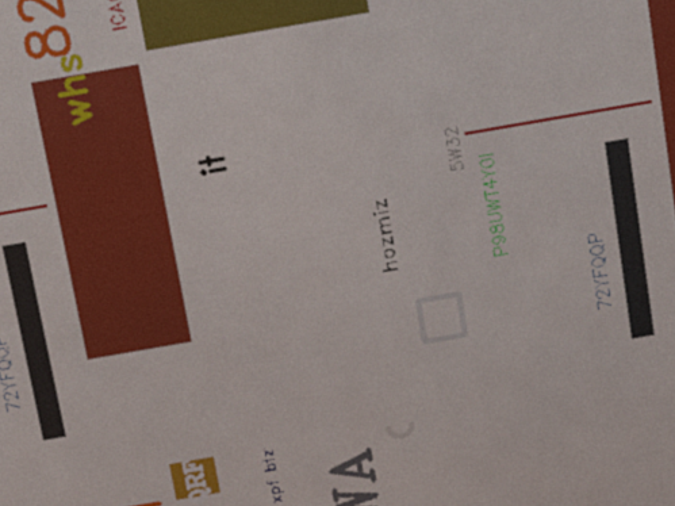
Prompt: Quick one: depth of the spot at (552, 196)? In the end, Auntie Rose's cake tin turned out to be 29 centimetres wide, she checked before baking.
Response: Relative to the camera, the spot at (552, 196) sits at a depth of 72 centimetres.

